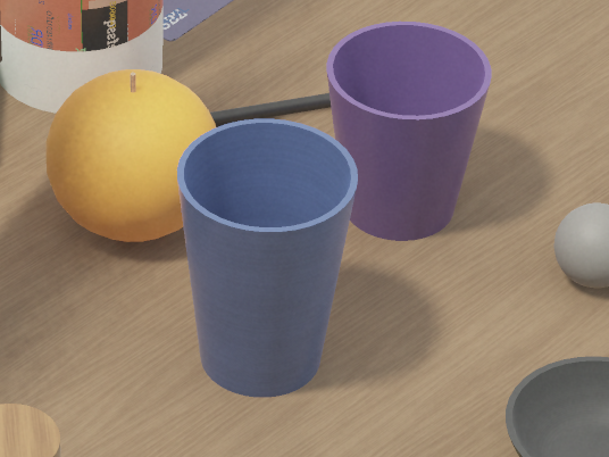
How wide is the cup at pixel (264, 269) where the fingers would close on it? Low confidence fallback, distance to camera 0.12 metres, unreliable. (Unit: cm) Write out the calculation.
Depth: about 125.7 cm
Edge pixels: (185, 241), (337, 273)
Span in the image = sqrt((337 - 185)^2 + (273 - 241)^2) = 155 px
Focal length: about 2860 px
Actual span = depth * span in the image / focal length = 125.7 * 155 / 2860 = 6.8 cm
